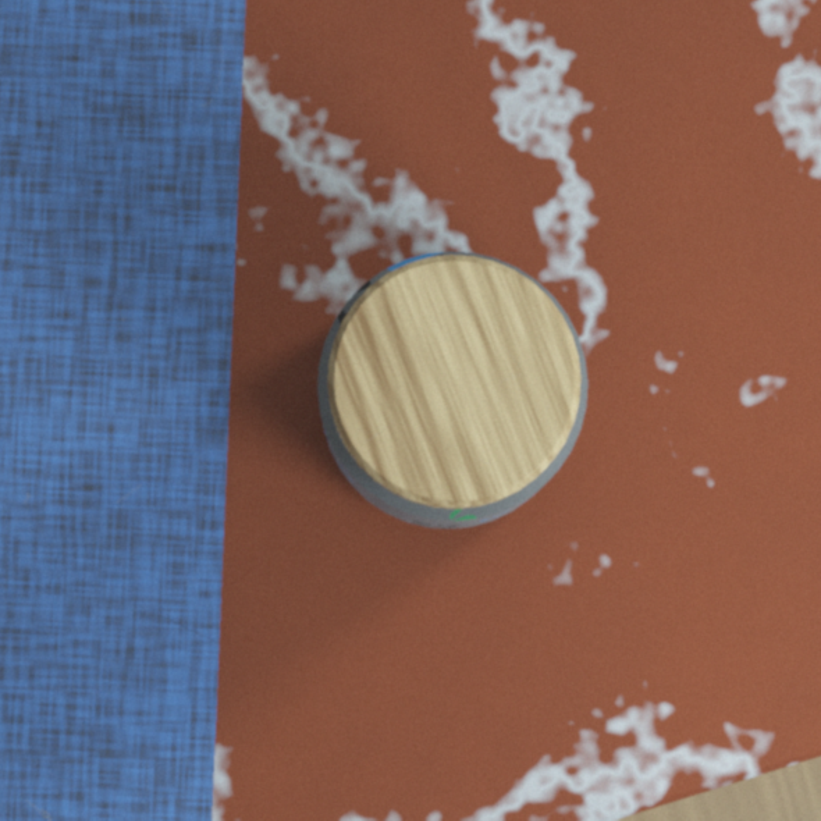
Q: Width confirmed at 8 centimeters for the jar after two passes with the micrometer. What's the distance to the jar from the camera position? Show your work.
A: True span = 8.0 cm (your figure)
Endpoints: (317, 390), (586, 390)
Span in pixels = 586 - 317 = 269 px
Focal length: about 3310 px
Distance from the camera = focal length * true span / span in pixels = 3310 * 8.0 / 269 = 98.4 cm
